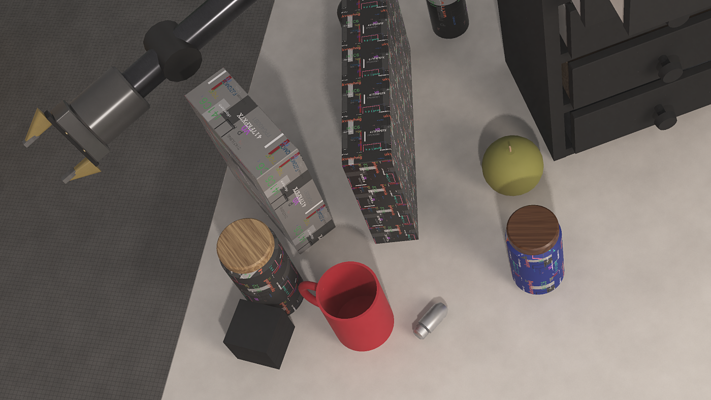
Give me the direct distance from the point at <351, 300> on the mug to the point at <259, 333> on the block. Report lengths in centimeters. Around 12.8 centimetres.
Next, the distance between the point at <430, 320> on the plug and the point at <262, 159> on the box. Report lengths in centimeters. About 28.2 centimetres apart.
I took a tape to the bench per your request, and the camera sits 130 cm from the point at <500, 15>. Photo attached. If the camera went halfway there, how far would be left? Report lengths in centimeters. That comes to 65 centimetres.
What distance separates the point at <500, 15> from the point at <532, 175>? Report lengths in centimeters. Straight line: 21.6 centimetres.
